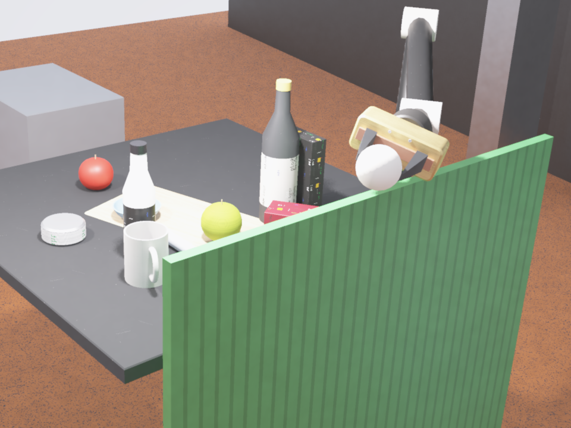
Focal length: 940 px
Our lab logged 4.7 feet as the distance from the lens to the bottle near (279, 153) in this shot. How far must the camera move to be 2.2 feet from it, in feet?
Going by the figure you gave, it's 2.5 feet.

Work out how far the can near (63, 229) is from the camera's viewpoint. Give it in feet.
Depth: 4.5 feet.

